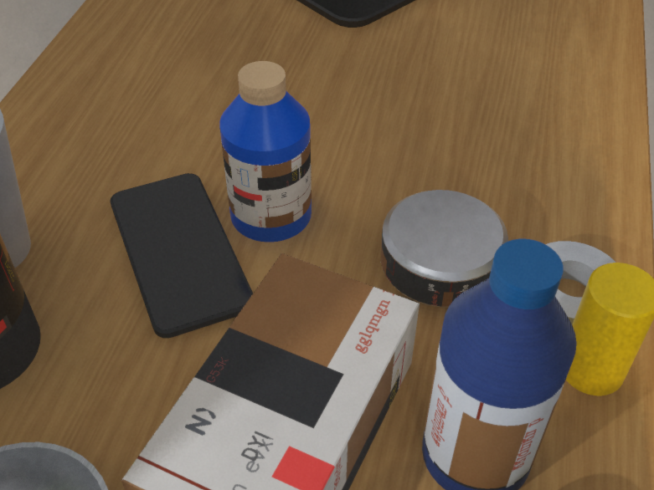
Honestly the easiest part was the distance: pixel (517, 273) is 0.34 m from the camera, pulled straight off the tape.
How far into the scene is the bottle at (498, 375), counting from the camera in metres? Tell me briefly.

0.358 m from the camera.

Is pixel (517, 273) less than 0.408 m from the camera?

Yep

